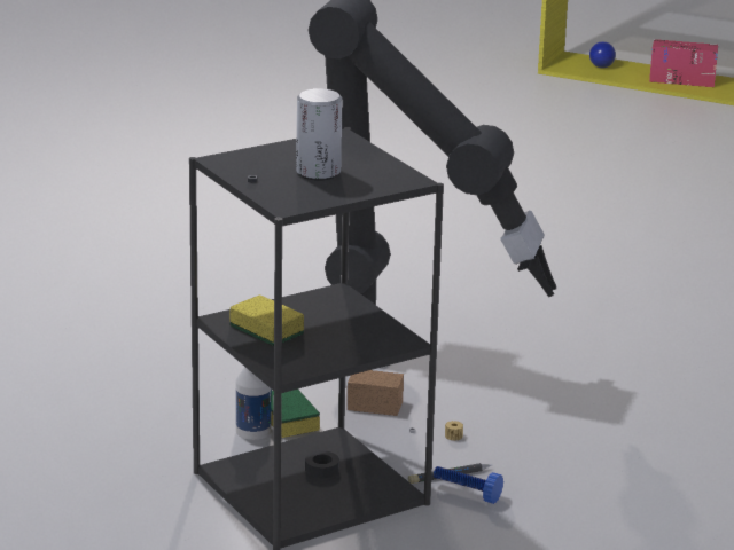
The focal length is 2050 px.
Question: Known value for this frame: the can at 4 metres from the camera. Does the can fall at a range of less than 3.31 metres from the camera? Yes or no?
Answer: No.

